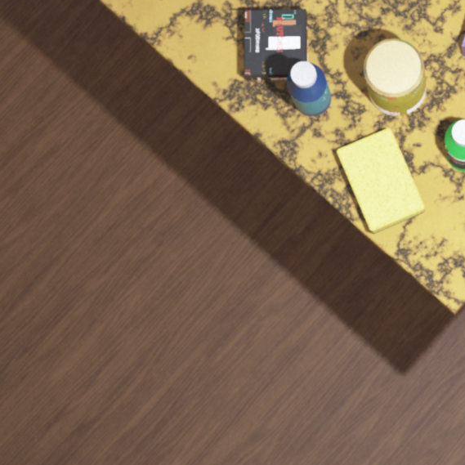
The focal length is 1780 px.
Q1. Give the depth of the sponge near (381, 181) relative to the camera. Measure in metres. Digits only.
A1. 2.23

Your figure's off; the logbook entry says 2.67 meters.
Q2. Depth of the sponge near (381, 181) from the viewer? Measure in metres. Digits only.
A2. 2.67

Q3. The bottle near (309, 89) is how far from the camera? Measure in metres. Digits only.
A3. 2.6

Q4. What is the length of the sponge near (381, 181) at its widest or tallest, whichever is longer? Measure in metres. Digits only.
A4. 0.14

